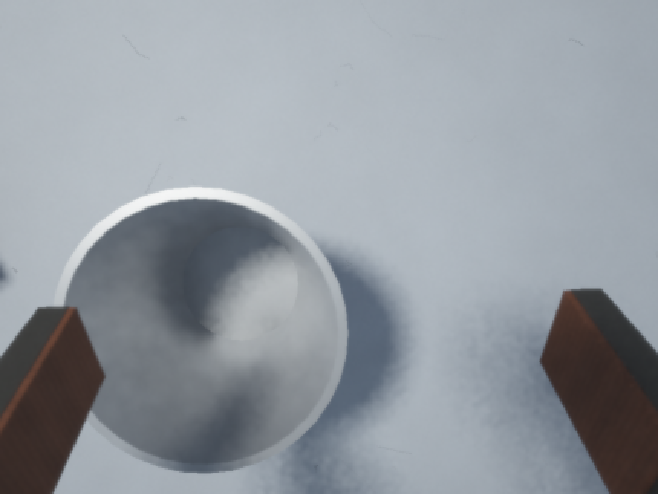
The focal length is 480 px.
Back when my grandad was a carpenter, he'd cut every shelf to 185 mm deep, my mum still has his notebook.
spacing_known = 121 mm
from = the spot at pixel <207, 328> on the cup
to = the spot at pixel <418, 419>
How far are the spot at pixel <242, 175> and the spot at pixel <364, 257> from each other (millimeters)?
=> 73 mm.
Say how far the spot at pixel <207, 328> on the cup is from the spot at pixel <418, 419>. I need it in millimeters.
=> 121 mm.
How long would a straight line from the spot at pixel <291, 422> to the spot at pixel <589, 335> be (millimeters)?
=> 95 mm.
